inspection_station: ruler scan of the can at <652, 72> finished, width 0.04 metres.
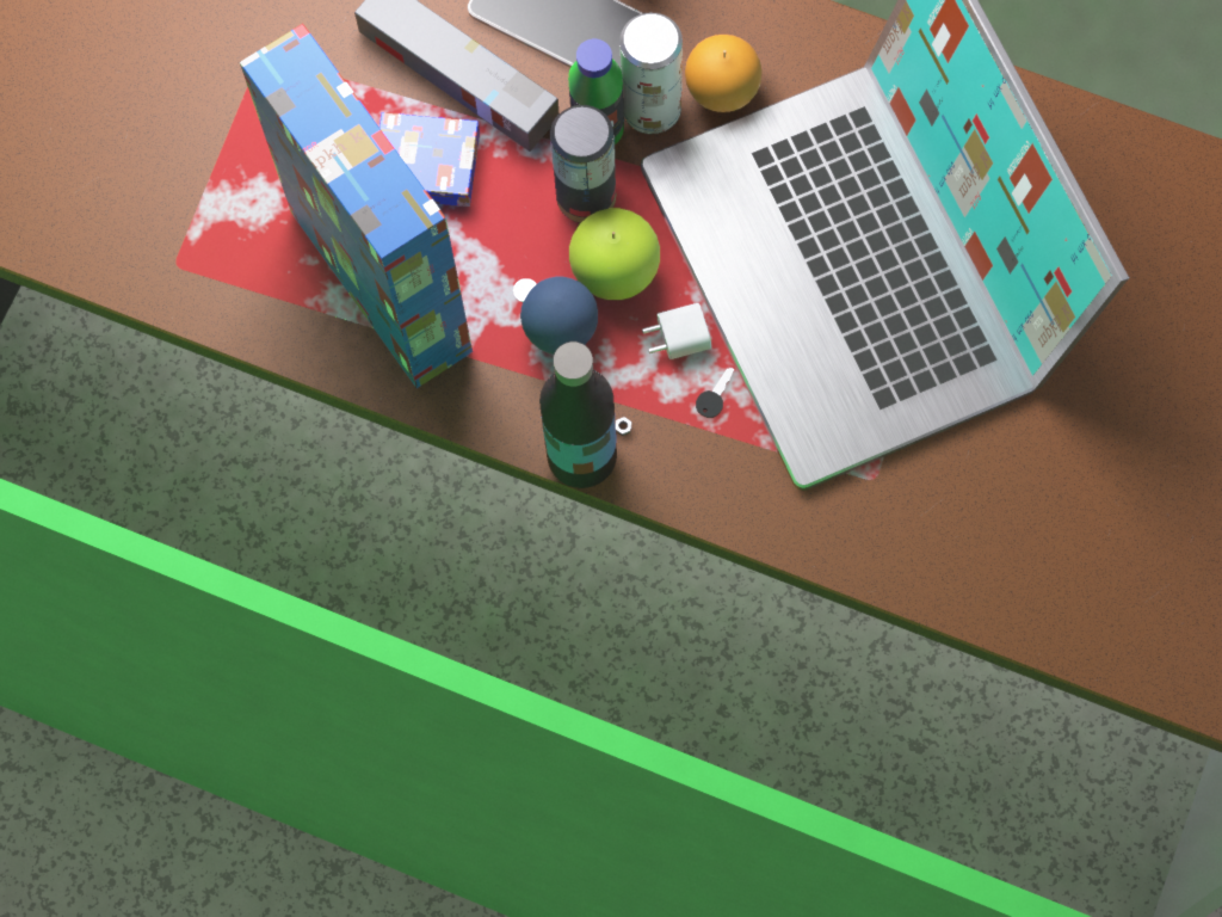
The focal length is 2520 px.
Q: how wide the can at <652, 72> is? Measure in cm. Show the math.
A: Physical size ~ 4.0 cm, as given
Answer: 4.0 cm
